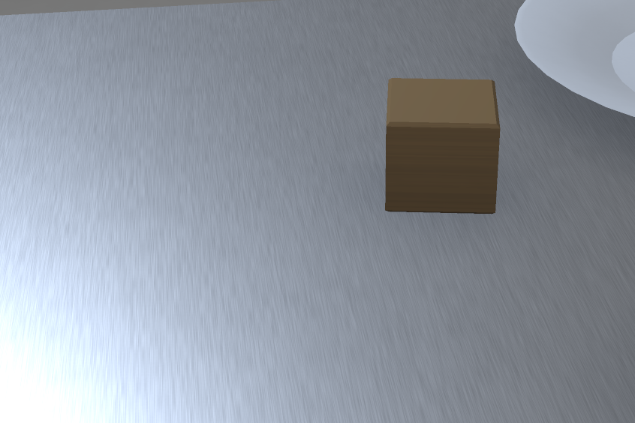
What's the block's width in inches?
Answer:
Maybe 1.5 inches.
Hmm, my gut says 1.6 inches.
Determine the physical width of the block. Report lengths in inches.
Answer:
Probably around 1.5 inches.
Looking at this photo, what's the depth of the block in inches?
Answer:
I'd say 17.5 inches.
